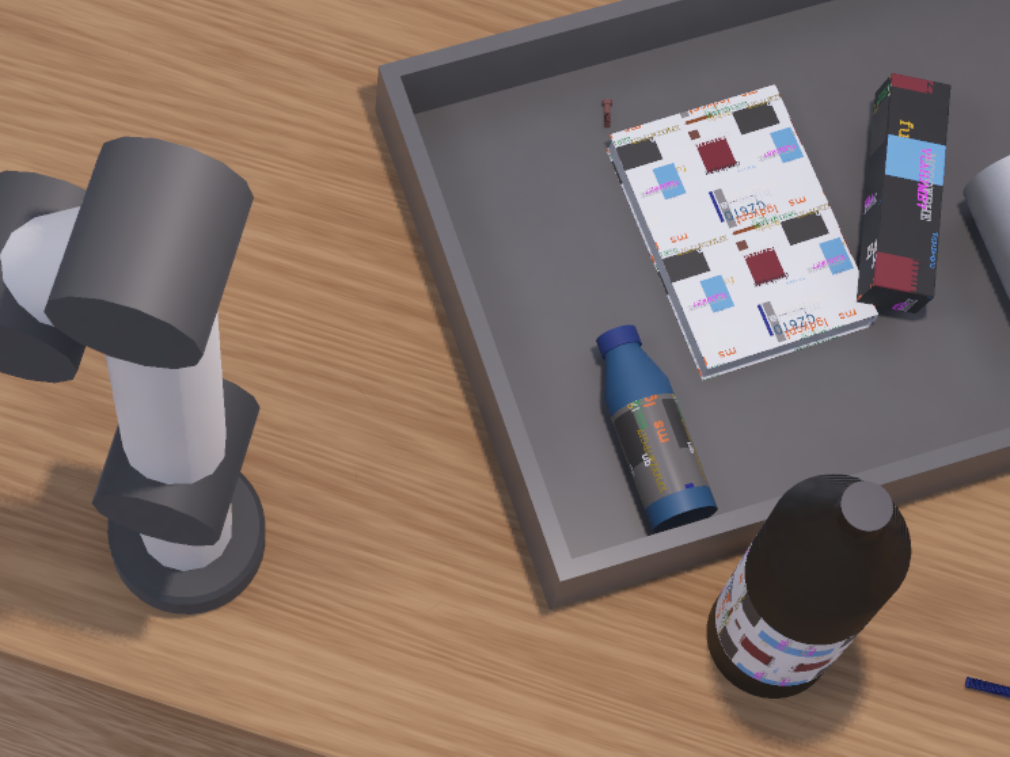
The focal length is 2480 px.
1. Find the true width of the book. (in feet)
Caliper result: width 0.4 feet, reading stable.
0.4 feet
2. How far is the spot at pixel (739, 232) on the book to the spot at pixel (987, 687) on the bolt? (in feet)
About 1.1 feet
